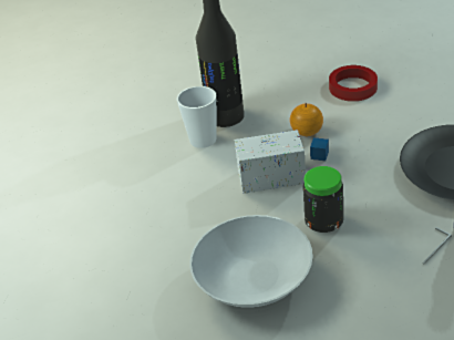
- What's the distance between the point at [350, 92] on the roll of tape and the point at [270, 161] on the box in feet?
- 1 foot
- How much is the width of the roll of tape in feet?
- 0.3 feet
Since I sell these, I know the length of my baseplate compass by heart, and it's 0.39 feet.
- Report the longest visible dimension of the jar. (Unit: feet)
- 0.4 feet
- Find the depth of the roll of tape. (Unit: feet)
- 5.1 feet
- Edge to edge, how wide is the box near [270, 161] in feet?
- 0.4 feet
